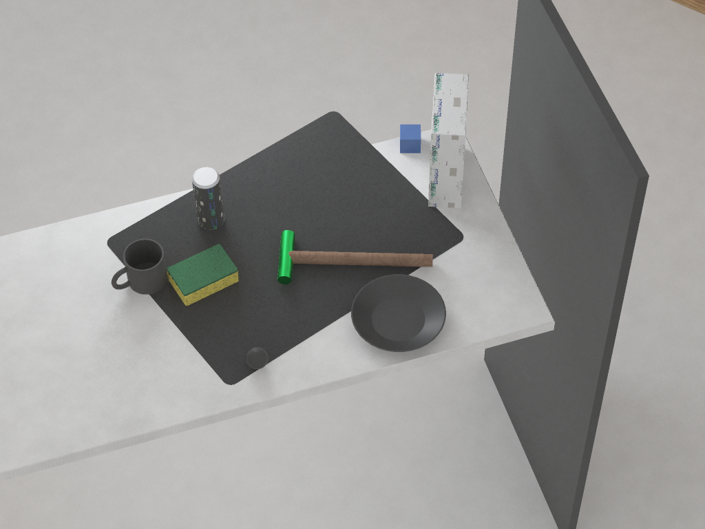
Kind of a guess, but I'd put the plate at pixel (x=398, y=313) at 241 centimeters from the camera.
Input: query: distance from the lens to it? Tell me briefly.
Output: The plate at pixel (x=398, y=313) has a depth from the camera of 304 centimeters.
